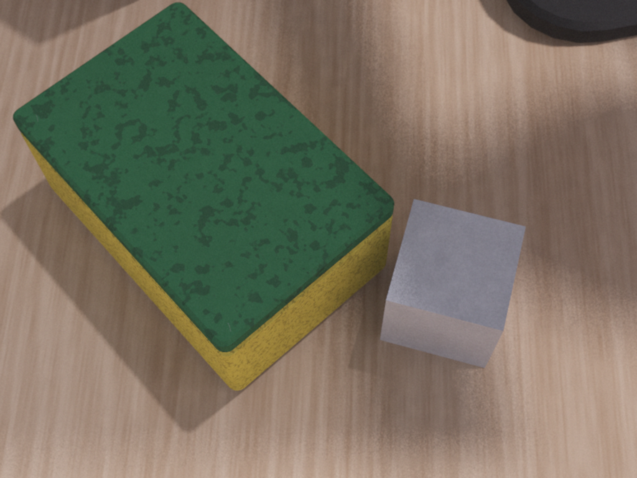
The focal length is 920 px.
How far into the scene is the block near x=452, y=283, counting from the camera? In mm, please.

231

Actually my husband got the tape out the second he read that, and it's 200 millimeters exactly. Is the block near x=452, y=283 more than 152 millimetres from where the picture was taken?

Yes.

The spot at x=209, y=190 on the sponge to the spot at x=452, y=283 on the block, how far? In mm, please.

57

